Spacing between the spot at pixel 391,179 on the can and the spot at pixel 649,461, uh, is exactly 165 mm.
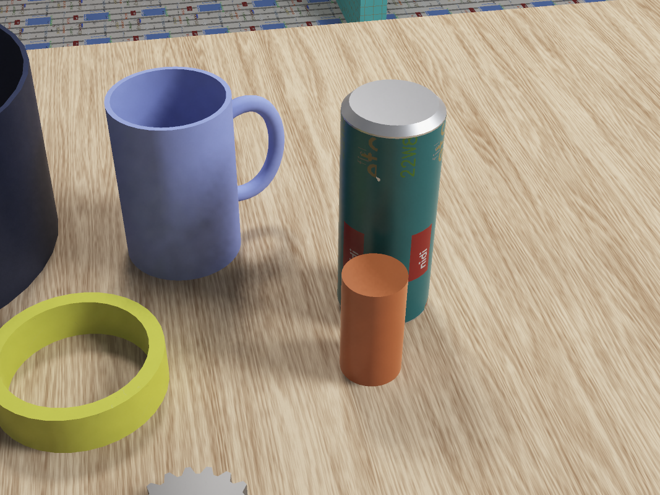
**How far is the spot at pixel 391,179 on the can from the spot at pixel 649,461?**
165 mm

